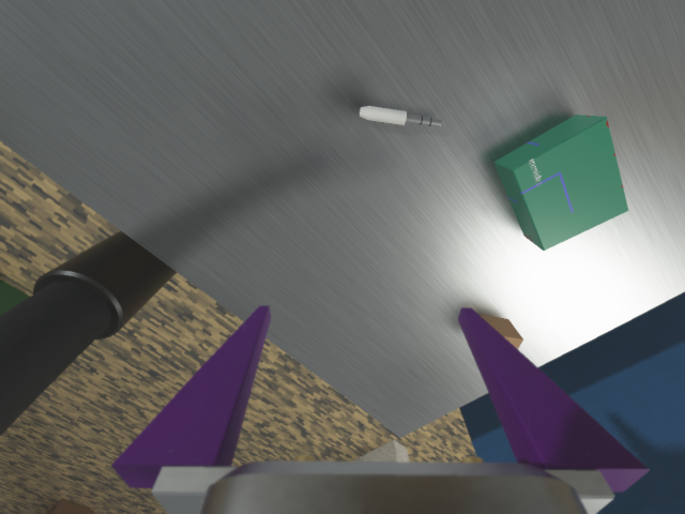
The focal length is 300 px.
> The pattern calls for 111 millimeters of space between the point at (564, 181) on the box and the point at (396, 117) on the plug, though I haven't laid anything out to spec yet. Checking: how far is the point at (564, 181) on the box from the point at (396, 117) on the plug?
141 millimeters
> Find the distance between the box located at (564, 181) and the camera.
236 millimeters
